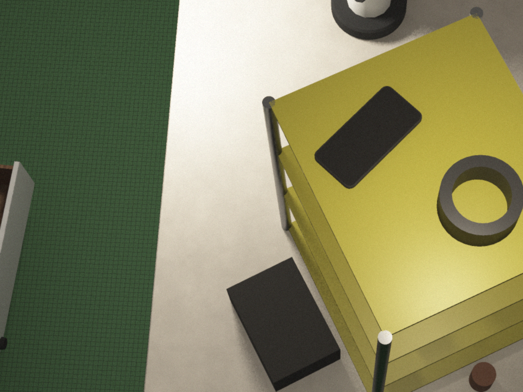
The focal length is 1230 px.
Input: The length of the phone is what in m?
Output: close to 0.14m
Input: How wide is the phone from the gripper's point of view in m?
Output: The phone: about 0.07m.
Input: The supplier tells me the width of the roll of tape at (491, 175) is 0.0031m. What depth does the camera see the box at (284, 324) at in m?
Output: Estimated at 2.02m.
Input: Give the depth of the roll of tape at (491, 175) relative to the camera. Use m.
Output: Maybe 1.59m.
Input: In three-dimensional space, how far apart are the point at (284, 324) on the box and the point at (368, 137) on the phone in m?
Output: Roughly 0.51m in a straight line.
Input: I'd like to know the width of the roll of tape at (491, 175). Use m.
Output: 0.0031m can't be right. It looks like about 0.11m.
